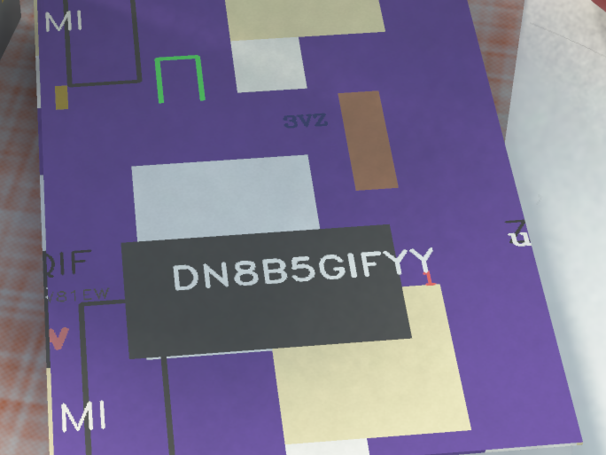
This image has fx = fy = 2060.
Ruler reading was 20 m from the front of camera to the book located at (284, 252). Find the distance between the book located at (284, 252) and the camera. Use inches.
I think there's been a mix-up: it looks like 20.1 inches, not 20 m.
